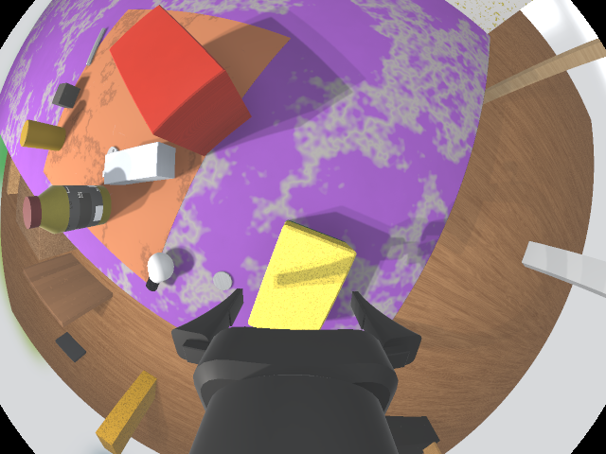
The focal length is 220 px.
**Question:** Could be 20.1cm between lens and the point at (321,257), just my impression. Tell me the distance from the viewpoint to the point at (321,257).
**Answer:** 16.4cm

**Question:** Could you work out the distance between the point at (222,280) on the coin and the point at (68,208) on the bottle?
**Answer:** 18.3cm

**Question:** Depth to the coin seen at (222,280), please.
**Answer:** 20.4cm

